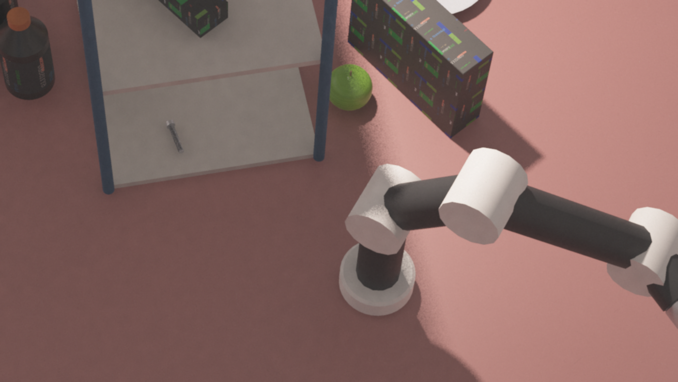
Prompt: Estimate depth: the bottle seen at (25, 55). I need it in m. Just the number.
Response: 2.29

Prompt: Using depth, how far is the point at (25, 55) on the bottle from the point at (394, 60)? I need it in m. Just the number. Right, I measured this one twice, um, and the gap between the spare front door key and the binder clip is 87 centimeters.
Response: 0.5

